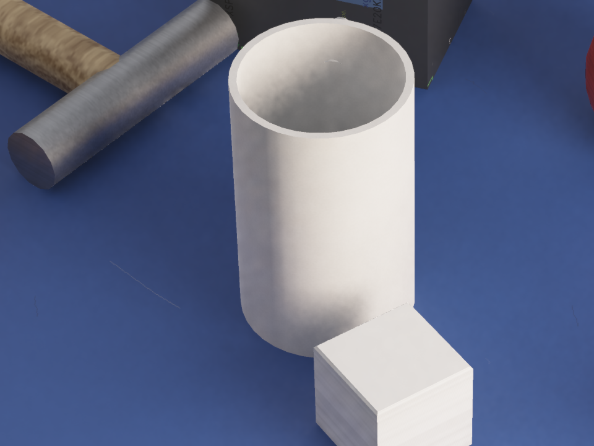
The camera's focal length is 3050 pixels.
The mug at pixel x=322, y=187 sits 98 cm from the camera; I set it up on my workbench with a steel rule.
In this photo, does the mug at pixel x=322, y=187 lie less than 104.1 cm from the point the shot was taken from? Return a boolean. True
